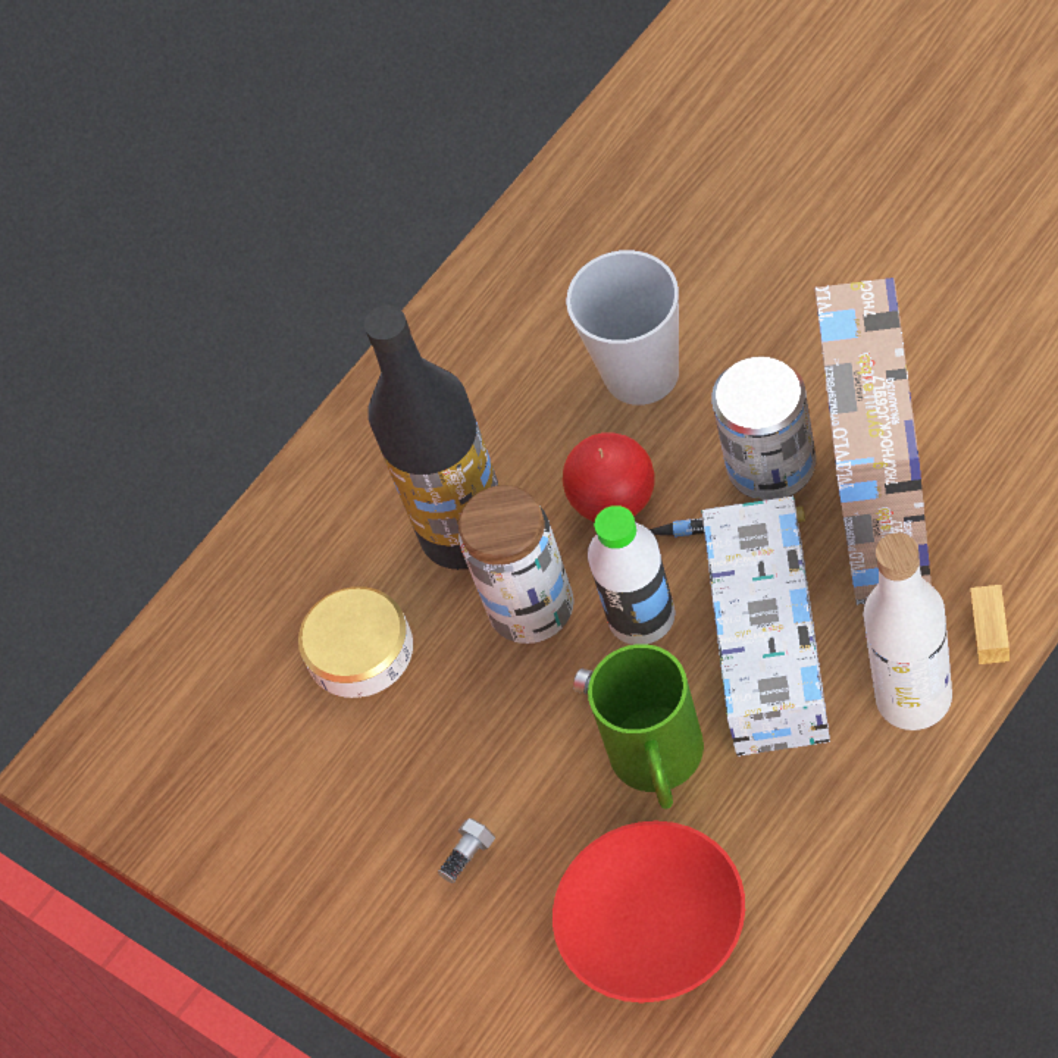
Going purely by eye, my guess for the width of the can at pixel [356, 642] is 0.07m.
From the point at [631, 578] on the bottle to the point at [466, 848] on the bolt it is 0.24m.
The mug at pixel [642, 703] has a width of 0.07m.
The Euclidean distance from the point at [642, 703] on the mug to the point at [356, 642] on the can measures 0.23m.
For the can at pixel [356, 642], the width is 0.08m.
